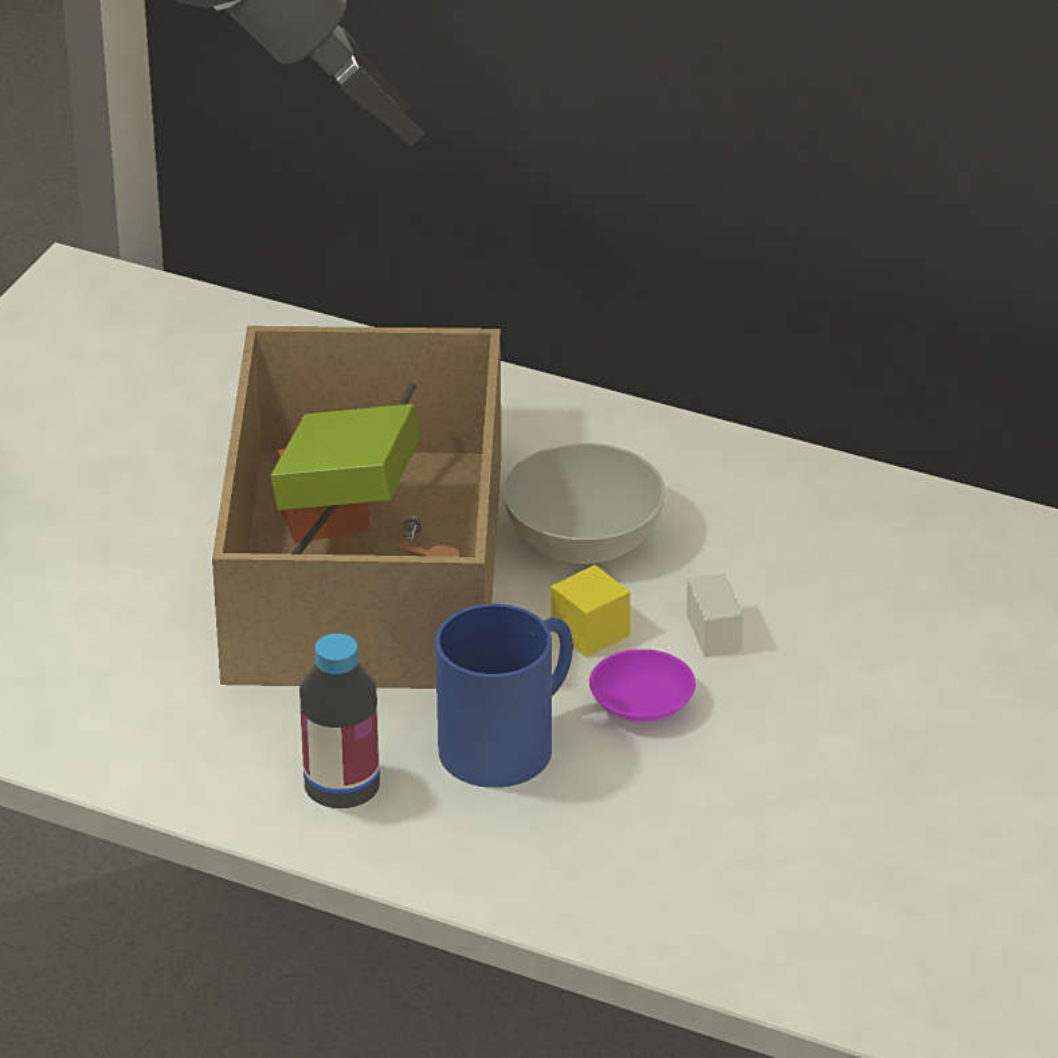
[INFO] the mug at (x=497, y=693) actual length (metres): 0.13
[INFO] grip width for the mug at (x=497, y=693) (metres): 0.08
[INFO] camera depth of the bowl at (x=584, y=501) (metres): 3.34
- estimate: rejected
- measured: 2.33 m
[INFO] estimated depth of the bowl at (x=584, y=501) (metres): 2.33
